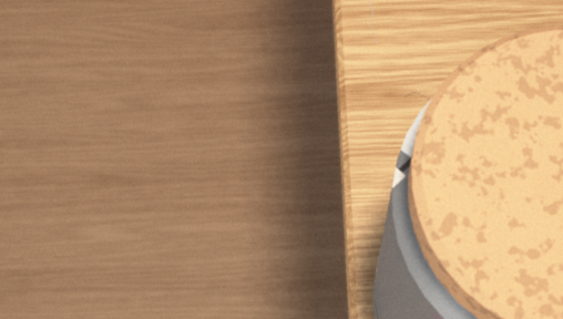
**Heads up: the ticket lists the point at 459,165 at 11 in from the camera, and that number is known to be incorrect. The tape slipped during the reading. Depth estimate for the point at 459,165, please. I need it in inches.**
9.3 in

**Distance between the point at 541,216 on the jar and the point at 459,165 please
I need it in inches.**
0.8 in

